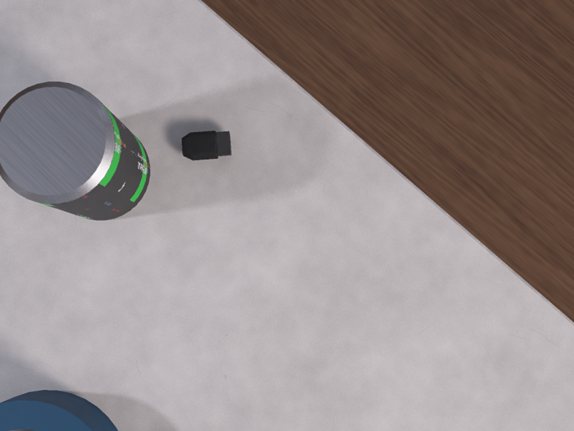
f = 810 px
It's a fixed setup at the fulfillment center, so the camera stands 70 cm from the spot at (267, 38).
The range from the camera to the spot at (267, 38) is 70 cm.
